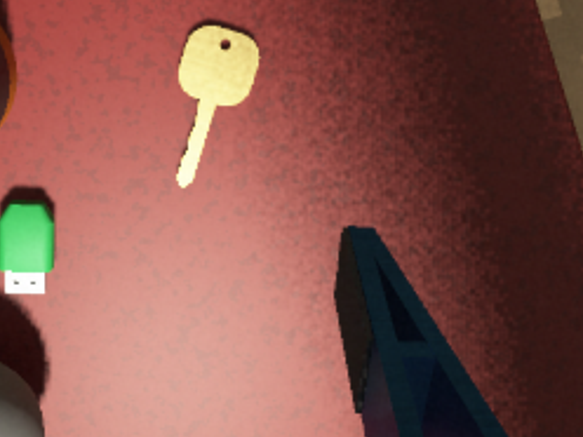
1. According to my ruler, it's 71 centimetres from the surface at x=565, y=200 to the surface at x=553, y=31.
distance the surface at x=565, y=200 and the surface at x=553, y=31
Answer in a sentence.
It comes to 71 centimetres.
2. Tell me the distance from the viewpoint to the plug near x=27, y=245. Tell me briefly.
Depth: 26.7 centimetres.
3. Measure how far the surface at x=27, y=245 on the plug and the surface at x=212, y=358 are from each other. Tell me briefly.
7.4 centimetres
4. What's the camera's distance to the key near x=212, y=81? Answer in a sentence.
The depth is 26.6 centimetres.
